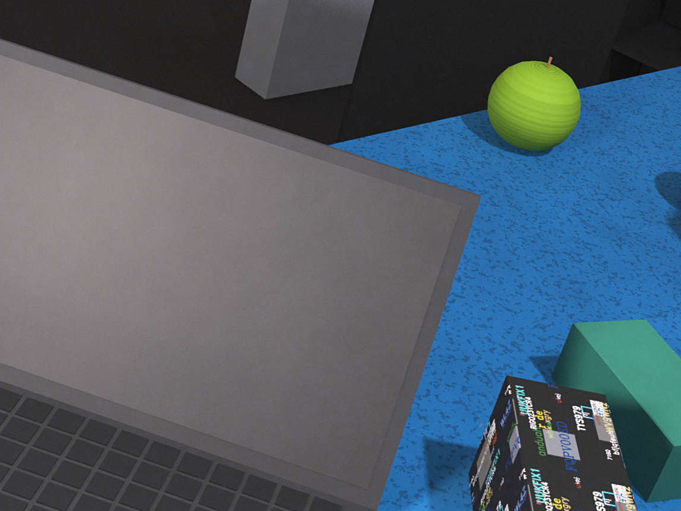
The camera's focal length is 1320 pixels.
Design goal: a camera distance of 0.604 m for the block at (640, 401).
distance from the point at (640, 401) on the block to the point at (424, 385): 0.138 m
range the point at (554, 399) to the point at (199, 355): 0.203 m
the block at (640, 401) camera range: 0.822 m
